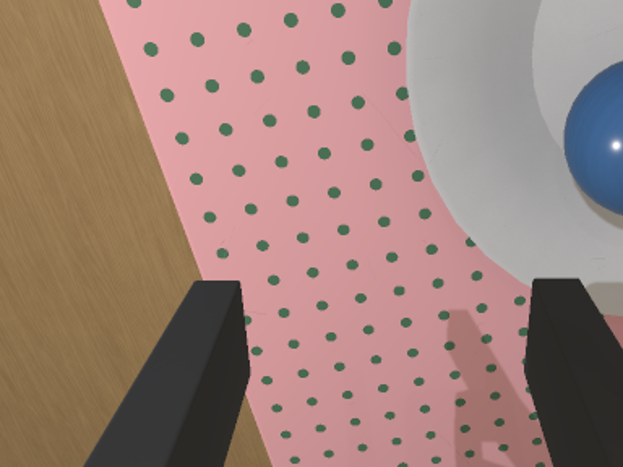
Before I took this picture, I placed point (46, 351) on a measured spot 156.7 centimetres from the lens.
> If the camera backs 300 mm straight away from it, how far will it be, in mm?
1867
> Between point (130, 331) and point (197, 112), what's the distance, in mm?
1332
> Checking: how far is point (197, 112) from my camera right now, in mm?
277
